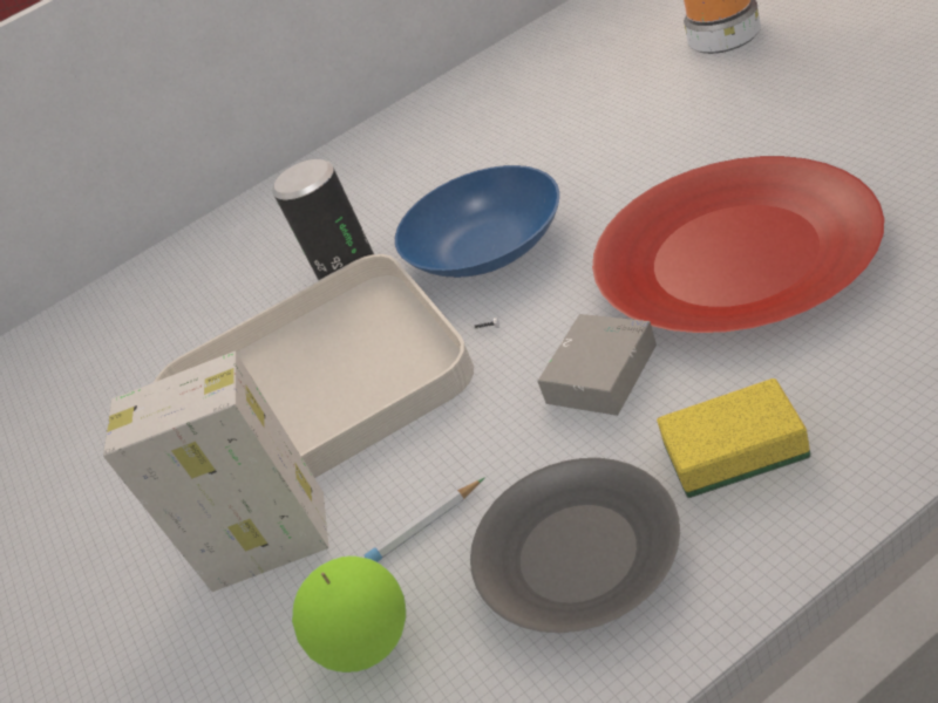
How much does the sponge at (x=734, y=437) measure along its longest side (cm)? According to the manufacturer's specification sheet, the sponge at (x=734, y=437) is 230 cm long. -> It looks closer to 9.2 cm, so I'd double-check that 230 cm.
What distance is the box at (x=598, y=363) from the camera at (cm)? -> 81.2 cm
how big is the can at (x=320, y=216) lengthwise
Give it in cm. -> 11.1 cm
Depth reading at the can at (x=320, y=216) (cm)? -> 100.9 cm
